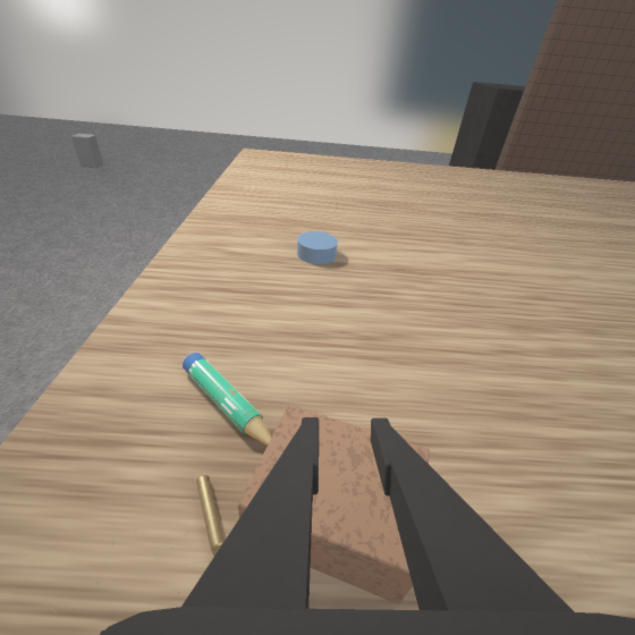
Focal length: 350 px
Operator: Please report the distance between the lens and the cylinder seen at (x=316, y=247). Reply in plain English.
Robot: The depth of the cylinder seen at (x=316, y=247) is 46.3 cm.
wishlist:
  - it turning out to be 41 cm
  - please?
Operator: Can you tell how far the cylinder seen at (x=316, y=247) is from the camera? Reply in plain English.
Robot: In camera coordinates, the cylinder seen at (x=316, y=247) has a depth of 46.3 cm.
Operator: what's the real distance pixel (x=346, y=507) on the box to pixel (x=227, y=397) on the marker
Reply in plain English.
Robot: A string stretched from pixel (x=346, y=507) on the box to pixel (x=227, y=397) on the marker would measure 12.4 cm.
